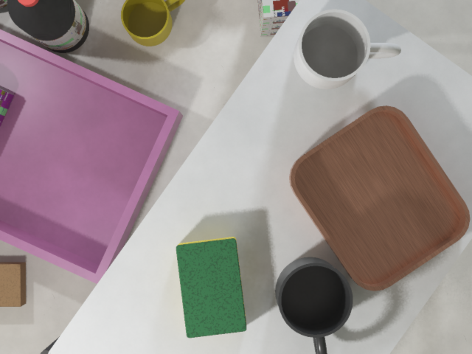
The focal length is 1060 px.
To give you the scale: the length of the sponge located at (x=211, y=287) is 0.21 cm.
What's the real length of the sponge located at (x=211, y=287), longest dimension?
It looks closer to 9.9 cm, so I'd double-check that 0.21 cm.
